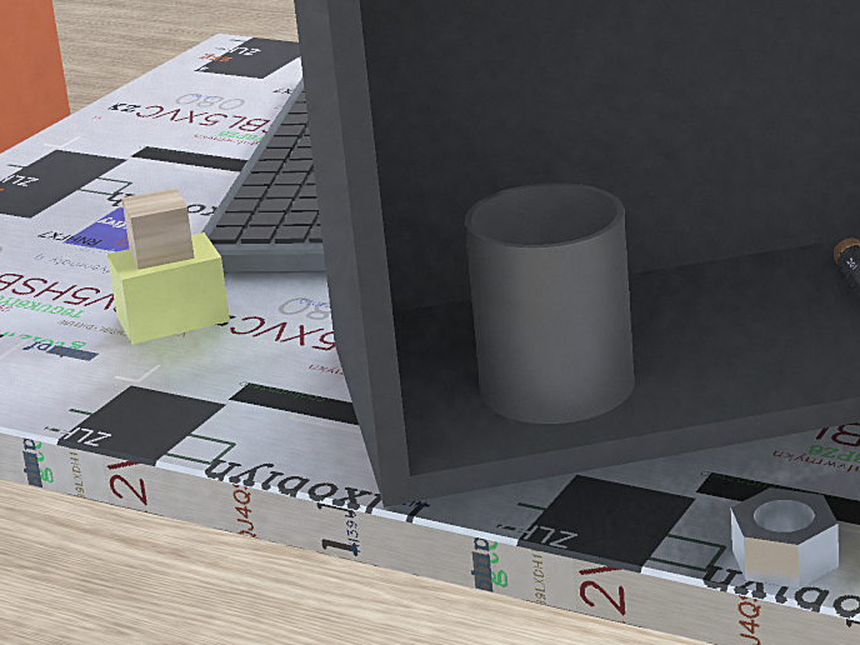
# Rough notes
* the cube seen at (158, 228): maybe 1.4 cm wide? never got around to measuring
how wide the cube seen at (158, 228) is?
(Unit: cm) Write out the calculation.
Distance from the camera ≈ 107.8 cm
Endpoints: (128, 234), (189, 222)
Size in the image = √((189 − 128)² + (234 − 222)²) = 62 px
Focal length ≈ 2130 px
Real size = distance from the camera × size in the image / focal length = 107.8 × 62 / 2130 = 3.1 cm
